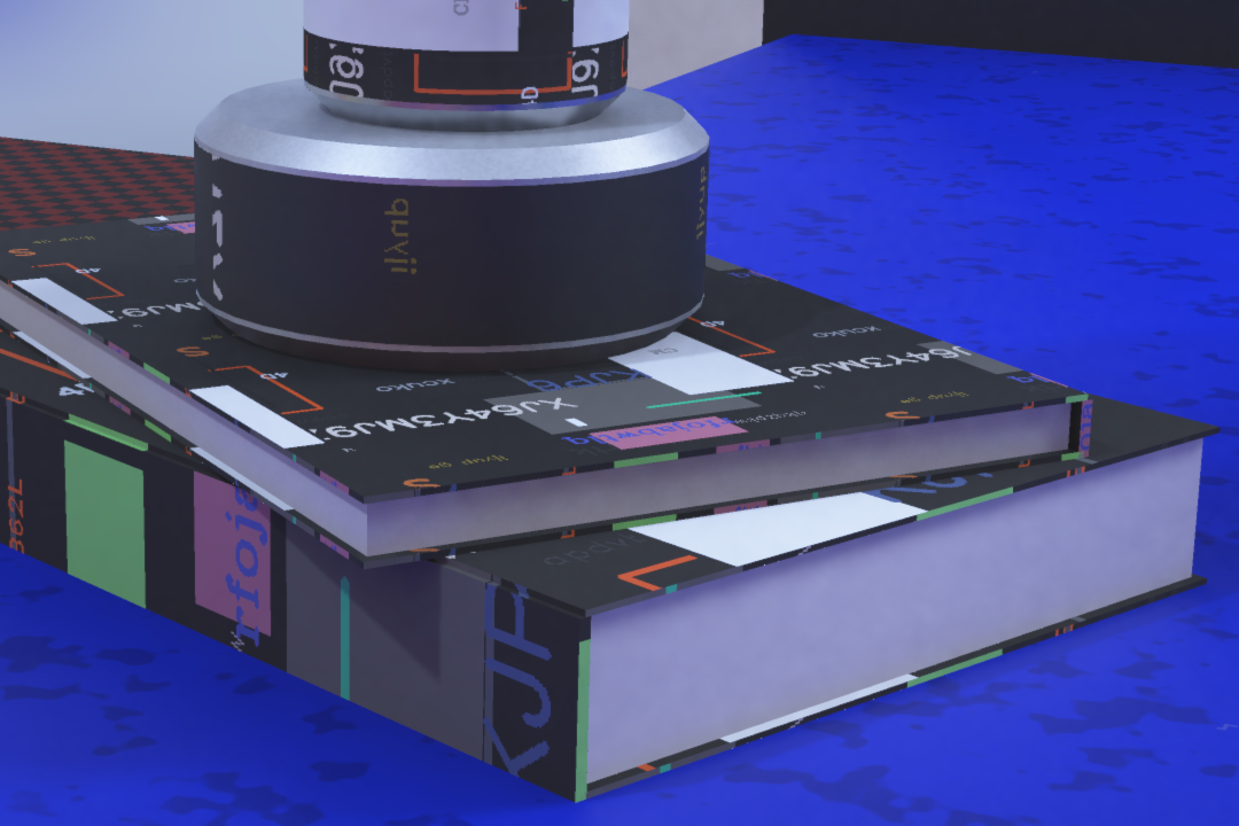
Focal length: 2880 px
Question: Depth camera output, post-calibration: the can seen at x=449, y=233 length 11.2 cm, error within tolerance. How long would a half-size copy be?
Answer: 5.6 cm

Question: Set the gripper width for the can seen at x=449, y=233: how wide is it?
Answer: about 5 cm

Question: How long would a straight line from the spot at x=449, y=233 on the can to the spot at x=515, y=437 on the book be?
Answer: about 5.6 cm

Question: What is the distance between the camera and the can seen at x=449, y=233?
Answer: about 59.3 cm

